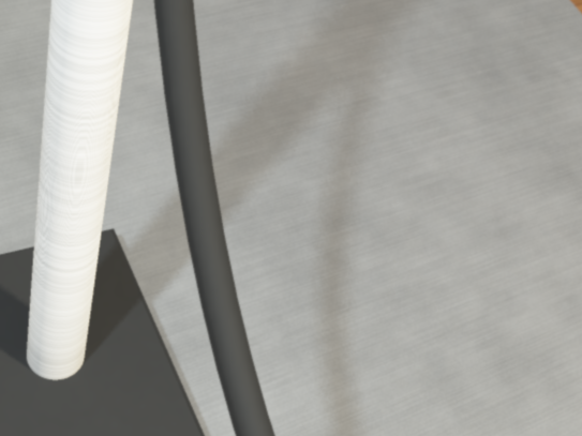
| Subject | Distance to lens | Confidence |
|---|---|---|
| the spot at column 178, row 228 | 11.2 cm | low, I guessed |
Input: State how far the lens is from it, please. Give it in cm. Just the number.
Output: 50.8
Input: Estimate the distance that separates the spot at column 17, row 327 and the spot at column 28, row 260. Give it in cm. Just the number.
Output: 2.9
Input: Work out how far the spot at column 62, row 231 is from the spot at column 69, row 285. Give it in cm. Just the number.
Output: 2.8
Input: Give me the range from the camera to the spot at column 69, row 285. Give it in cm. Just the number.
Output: 39.4
